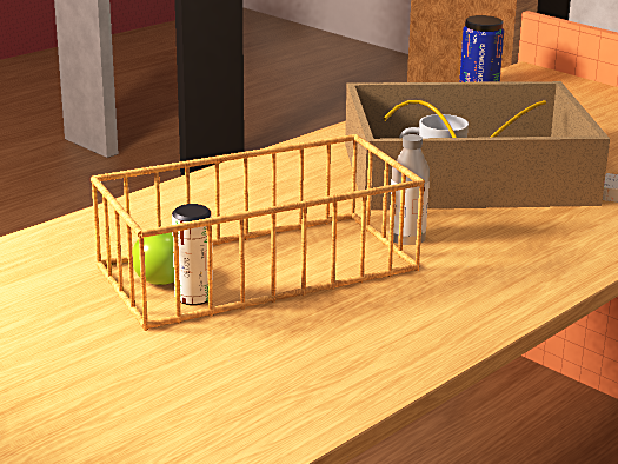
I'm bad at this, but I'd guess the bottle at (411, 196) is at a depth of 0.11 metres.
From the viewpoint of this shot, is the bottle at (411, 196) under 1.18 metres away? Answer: no
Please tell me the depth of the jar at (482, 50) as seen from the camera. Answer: about 2.51 metres
